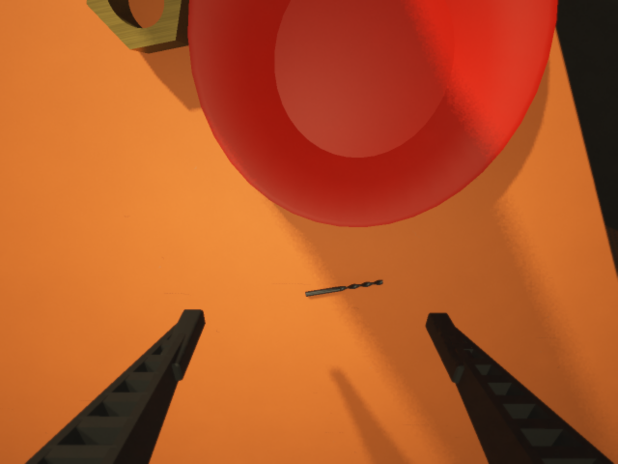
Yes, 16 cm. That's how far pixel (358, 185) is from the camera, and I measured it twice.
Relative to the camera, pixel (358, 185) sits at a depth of 16 cm.
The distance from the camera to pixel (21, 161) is 15.9 cm.
